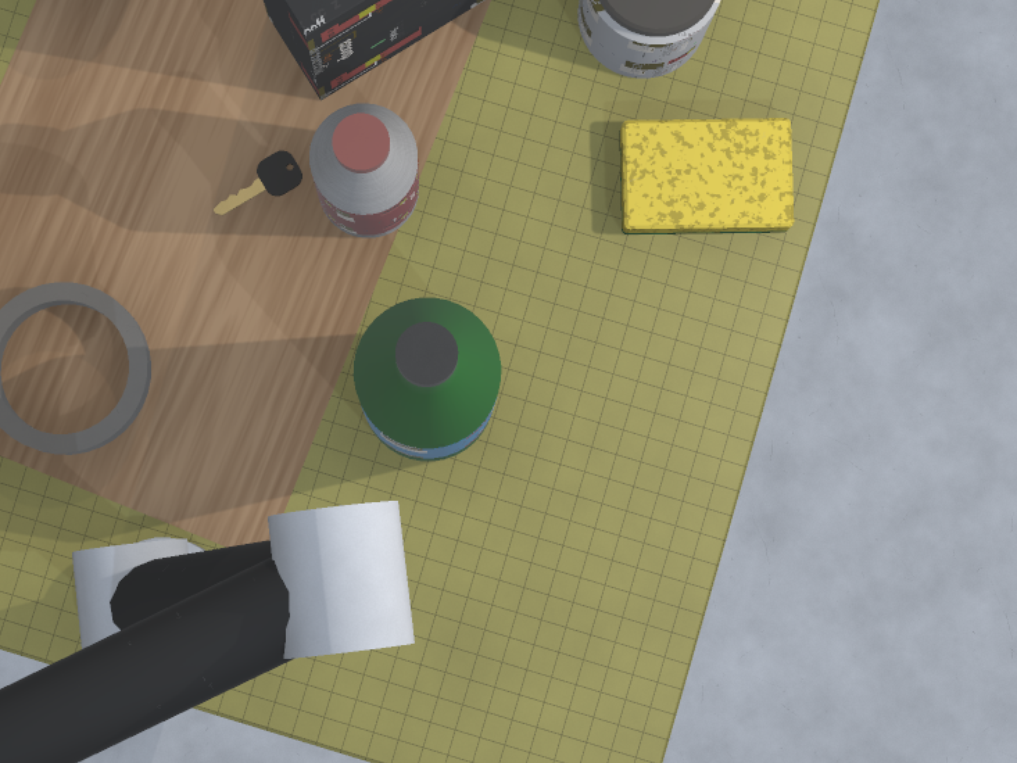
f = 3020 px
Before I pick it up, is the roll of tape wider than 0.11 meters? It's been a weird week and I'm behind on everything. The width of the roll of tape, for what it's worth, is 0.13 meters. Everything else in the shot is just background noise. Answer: Yes
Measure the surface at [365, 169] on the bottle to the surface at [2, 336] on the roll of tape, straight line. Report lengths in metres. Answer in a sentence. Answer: The distance from the surface at [365, 169] on the bottle to the surface at [2, 336] on the roll of tape is 0.36 meters.
